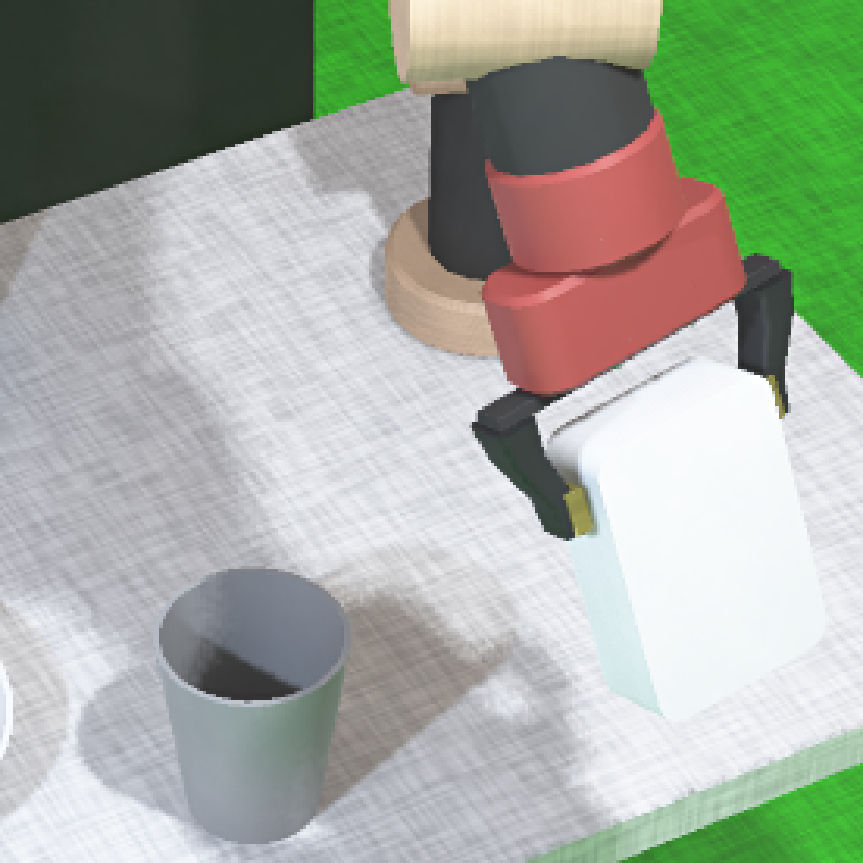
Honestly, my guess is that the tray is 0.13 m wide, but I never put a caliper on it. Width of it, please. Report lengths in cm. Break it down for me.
Depth ≈ 152.1 cm
Opposite edges: (573, 567), (798, 511)
Span in the image = √((798 − 573)² + (567 − 511)²) = 232 px
Focal length ≈ 3950 px
Physical span = depth × span in the image / focal length = 152.1 × 232 / 3950 = 8.9 cm
